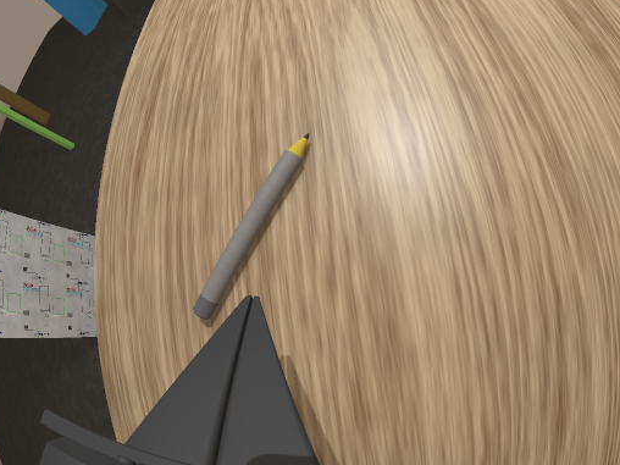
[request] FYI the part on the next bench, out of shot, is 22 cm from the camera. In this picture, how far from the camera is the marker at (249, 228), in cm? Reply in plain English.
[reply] The marker at (249, 228) is at a depth of 16.3 cm.
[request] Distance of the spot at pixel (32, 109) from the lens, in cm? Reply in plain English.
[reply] In camera coordinates, the spot at pixel (32, 109) has a depth of 152.5 cm.
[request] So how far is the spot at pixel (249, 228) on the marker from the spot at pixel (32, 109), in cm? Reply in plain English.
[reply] In the real scene, the spot at pixel (249, 228) on the marker and the spot at pixel (32, 109) are separated by 273.4 cm, point to point.
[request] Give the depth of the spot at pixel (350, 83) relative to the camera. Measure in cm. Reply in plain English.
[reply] The camera is separated from the spot at pixel (350, 83) by 17.7 cm.
